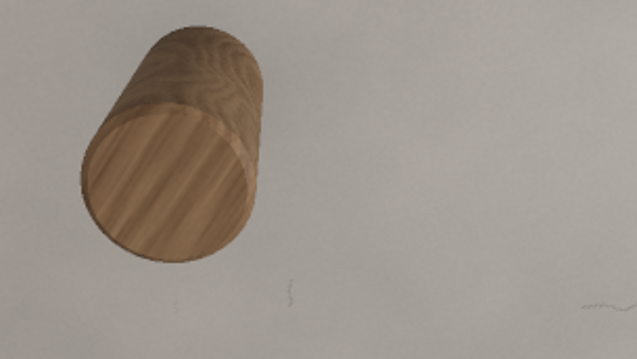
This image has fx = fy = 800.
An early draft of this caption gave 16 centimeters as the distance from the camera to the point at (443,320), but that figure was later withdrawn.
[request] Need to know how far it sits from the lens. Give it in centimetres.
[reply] 16.2 centimeters
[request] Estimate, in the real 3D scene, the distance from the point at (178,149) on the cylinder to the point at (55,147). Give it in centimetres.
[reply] 5.6 centimeters
